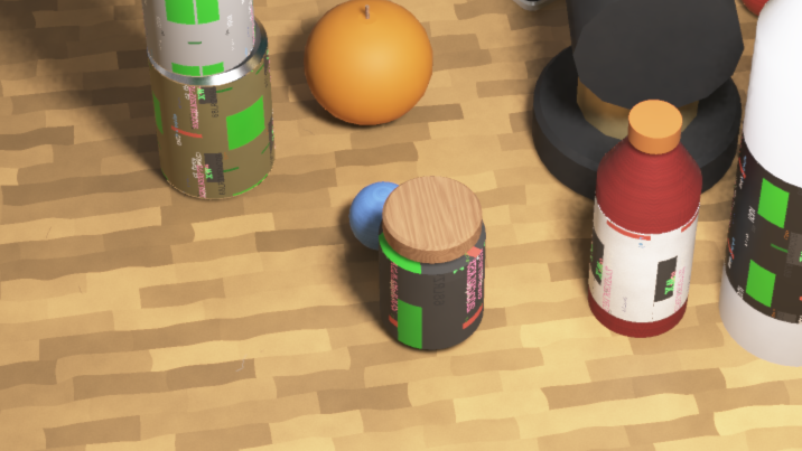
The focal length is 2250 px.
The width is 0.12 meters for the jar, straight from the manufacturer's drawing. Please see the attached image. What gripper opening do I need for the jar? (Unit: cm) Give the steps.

Physical span = 12.0 cm (given)
So the width is 12.0 cm.
